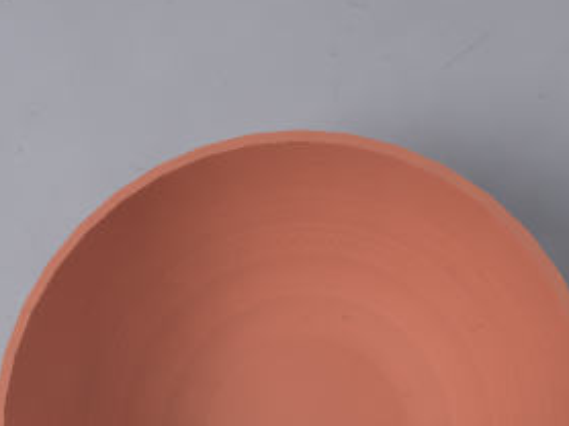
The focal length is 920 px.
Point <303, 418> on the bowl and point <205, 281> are 0.048m apart.
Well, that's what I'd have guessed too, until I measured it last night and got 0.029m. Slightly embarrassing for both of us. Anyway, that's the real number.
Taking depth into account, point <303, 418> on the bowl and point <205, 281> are 0.029m apart.
